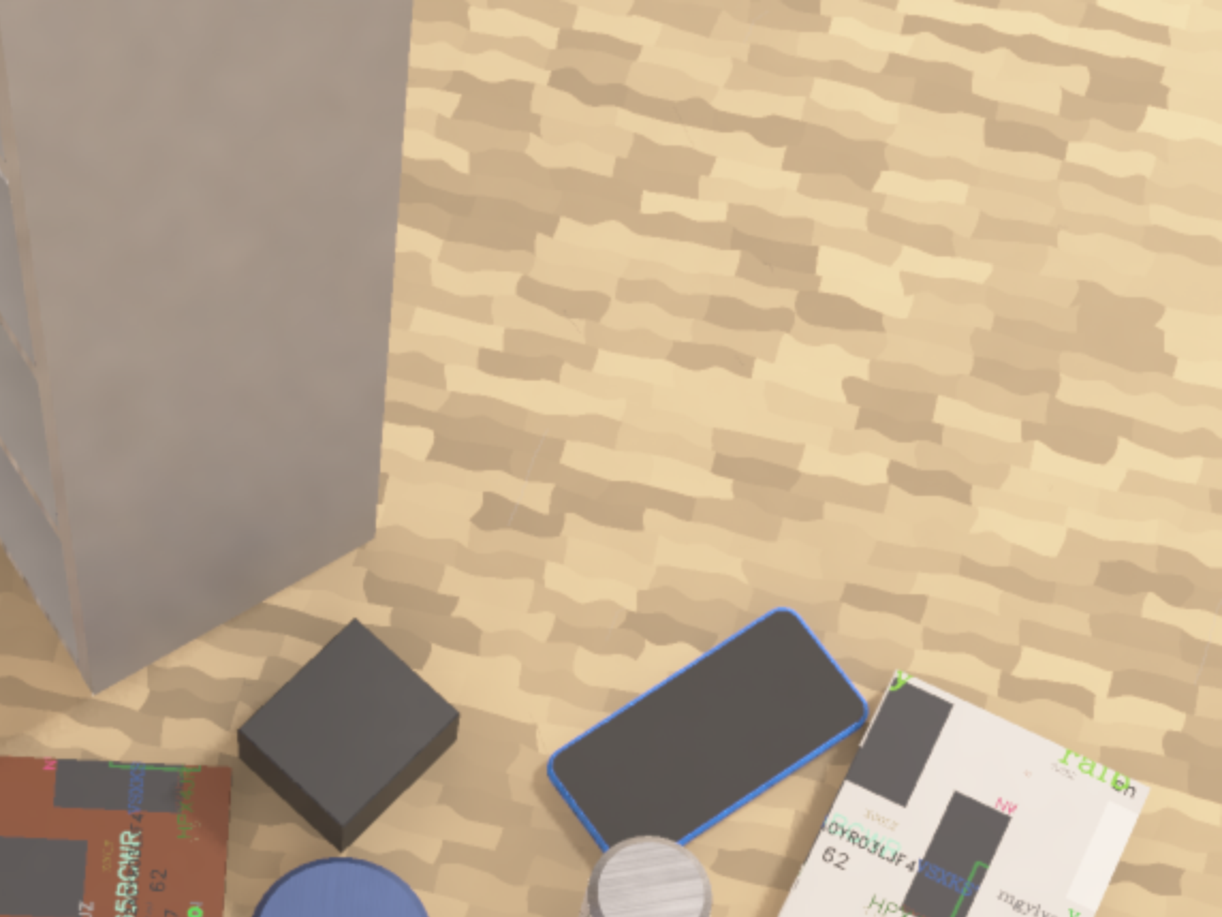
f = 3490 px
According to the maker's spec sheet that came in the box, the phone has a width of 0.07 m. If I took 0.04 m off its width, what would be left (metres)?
0.03 m
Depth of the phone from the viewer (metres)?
about 1.64 m
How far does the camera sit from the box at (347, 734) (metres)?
about 1.6 m
